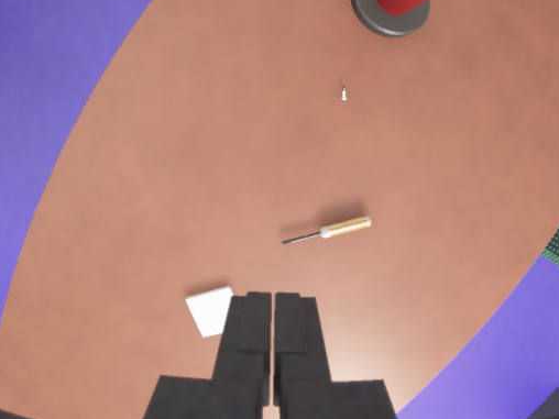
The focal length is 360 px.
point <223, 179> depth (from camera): 15.7 inches
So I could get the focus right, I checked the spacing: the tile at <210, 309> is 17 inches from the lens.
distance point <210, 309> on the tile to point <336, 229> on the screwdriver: 7.2 inches
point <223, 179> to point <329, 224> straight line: 5.2 inches
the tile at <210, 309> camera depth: 17 inches
